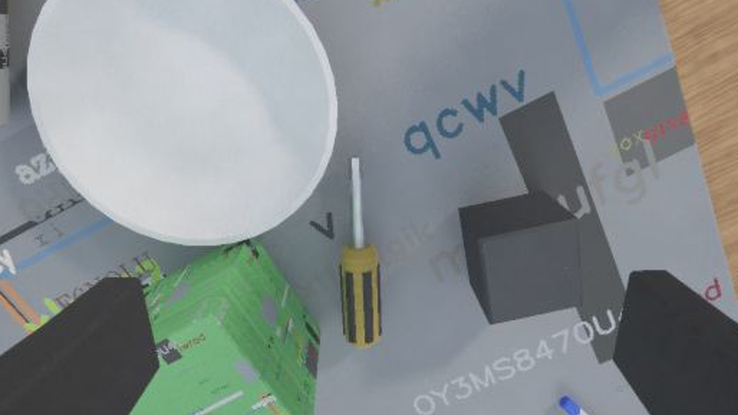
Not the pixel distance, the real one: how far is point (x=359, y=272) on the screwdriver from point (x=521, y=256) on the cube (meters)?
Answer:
About 0.07 m apart.
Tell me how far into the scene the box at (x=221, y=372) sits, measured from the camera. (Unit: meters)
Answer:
0.18 m from the camera.
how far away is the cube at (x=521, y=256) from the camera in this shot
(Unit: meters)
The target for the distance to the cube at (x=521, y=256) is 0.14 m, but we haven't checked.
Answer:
Approximately 0.21 m.
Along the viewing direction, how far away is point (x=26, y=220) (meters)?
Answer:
0.24 m, roughly.
